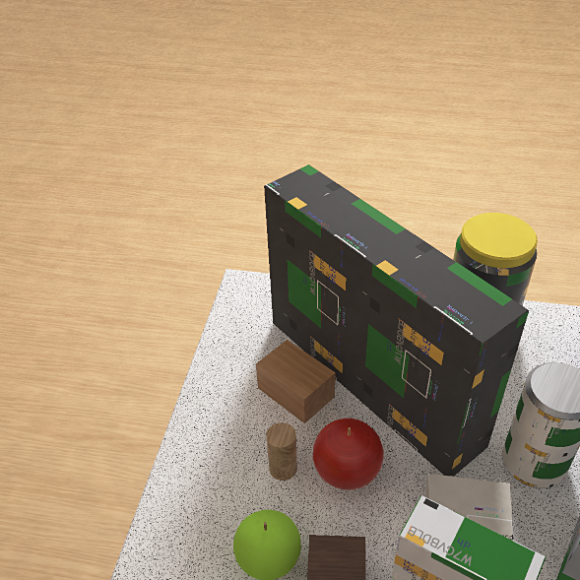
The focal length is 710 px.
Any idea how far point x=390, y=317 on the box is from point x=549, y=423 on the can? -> 17 centimeters
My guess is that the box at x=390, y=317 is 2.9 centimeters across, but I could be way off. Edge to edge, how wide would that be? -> 29.5 centimeters
